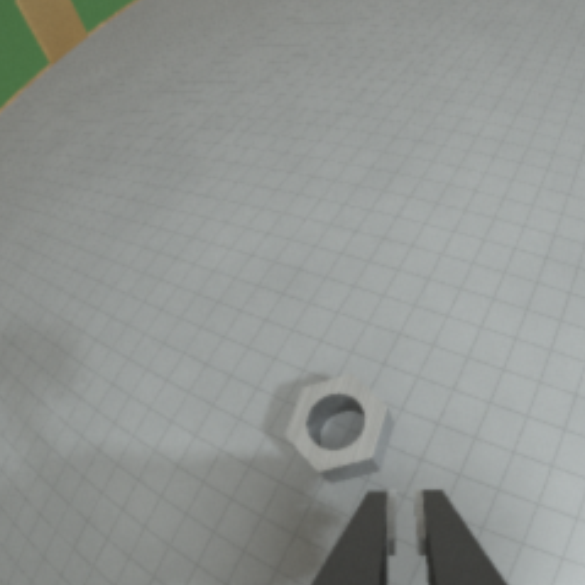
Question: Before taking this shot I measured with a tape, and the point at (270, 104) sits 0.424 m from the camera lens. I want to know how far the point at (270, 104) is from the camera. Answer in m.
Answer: 0.424

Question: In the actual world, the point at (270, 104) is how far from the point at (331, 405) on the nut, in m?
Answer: 0.302

